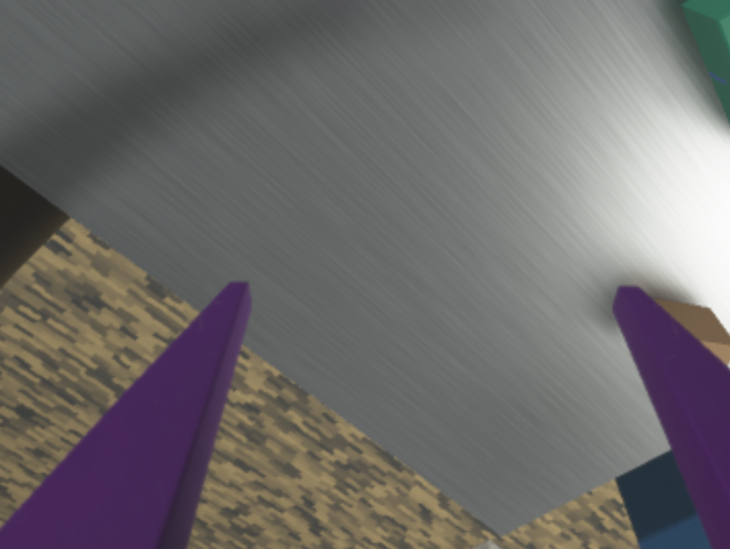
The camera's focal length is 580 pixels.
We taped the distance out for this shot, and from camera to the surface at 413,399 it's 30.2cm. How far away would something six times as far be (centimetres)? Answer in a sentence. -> That comes to 181.2 cm.
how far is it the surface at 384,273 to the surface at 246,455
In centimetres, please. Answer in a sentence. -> As the crow flies, the surface at 384,273 to the surface at 246,455 is 111.7 cm.
